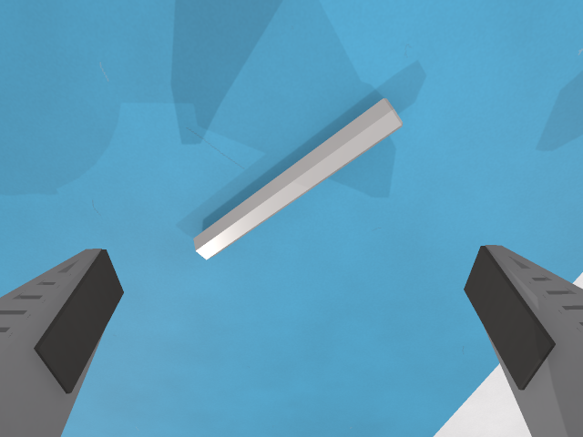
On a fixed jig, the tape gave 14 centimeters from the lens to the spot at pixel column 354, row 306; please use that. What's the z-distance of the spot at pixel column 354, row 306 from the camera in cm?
It's 14 centimeters away.
